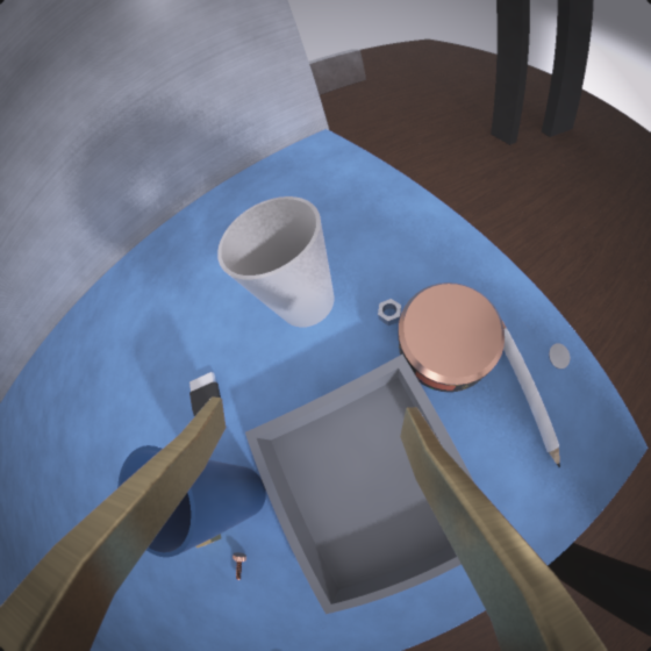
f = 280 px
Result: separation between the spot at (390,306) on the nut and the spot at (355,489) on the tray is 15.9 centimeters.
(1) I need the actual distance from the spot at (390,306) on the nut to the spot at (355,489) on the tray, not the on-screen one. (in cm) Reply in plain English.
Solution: Measured in 3D, the distance from the spot at (390,306) on the nut to the spot at (355,489) on the tray is 15.9 centimeters.
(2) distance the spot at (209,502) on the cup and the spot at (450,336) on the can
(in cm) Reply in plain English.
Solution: Going straight from the spot at (209,502) on the cup to the spot at (450,336) on the can covers 19.2 centimeters.
